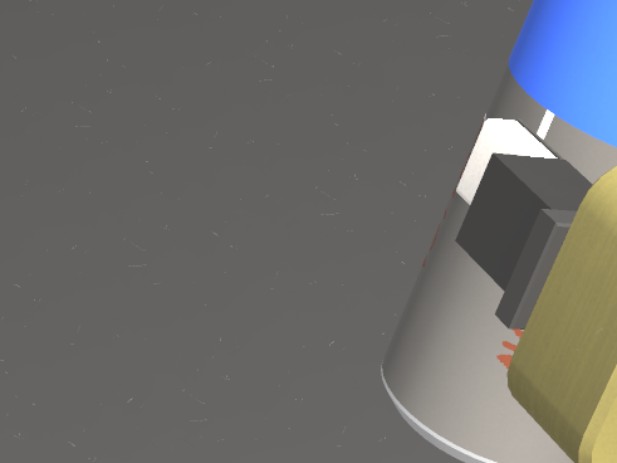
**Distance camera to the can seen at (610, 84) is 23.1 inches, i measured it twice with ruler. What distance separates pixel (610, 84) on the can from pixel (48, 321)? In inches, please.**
65.2 inches

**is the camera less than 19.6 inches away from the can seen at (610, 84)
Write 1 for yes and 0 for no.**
0

